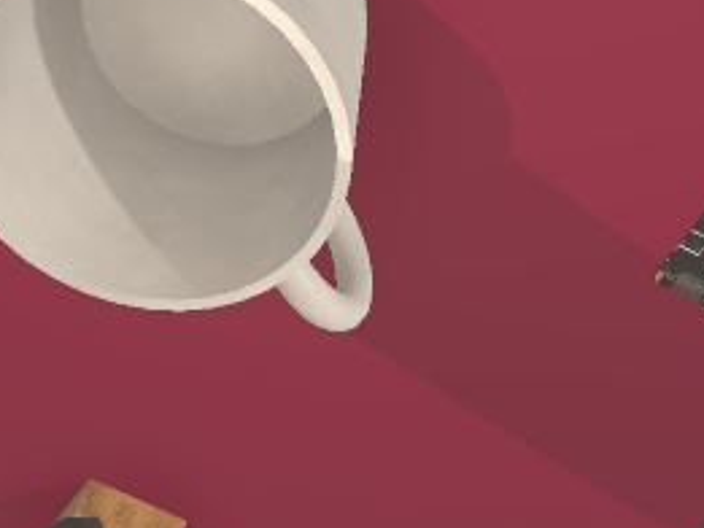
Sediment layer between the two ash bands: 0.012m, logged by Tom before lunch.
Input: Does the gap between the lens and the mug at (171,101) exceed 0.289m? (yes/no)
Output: No.
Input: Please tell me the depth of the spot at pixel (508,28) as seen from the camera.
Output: 0.234m.
